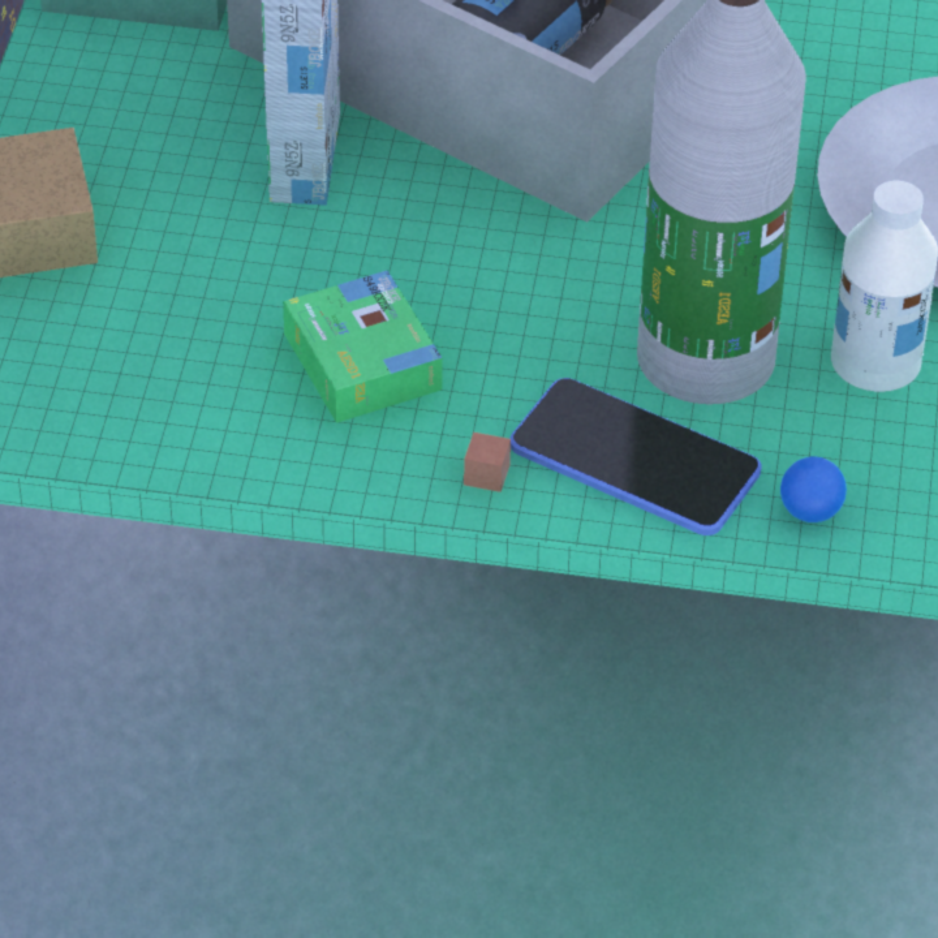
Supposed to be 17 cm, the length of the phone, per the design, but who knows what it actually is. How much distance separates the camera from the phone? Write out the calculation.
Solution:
Real size ≈ 14.6 cm
Edge pixels: (530, 410), (741, 501)
Size in the image = √((741 - 530)² + (501 - 410)²) = 230 px
Focal length ≈ 3460 px
Distance from the camera = focal length × real size / size in the image = 3460 × 14.6 / 230 = 219.6 cm
